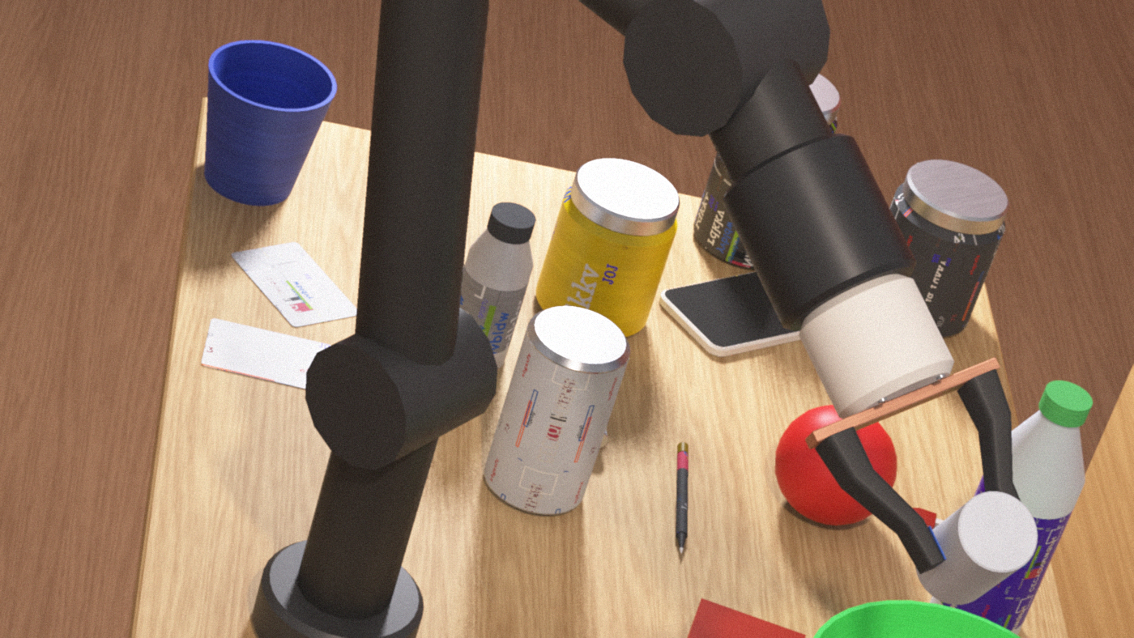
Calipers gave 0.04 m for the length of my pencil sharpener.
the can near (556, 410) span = 0.13 m
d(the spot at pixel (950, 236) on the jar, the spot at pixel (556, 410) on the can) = 0.41 m
